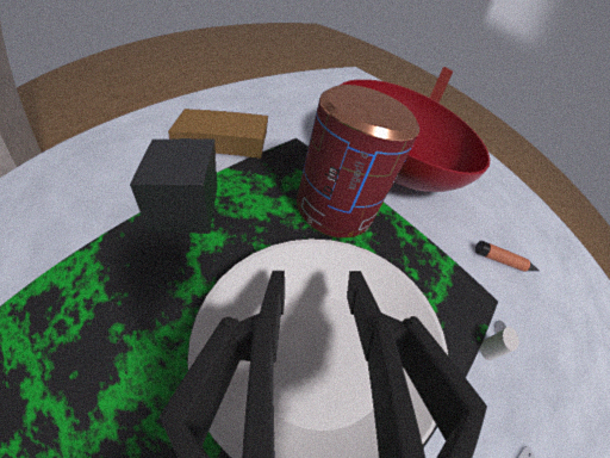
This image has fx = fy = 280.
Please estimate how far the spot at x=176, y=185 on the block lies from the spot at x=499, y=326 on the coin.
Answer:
30.2 centimeters
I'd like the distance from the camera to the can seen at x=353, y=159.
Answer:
17 centimeters
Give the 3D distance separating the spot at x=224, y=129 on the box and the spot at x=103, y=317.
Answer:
21.2 centimeters
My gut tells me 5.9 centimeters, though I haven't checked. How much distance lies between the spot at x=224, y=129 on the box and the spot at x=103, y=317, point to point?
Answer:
21.2 centimeters
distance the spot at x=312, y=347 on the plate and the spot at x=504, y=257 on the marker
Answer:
23.4 centimeters
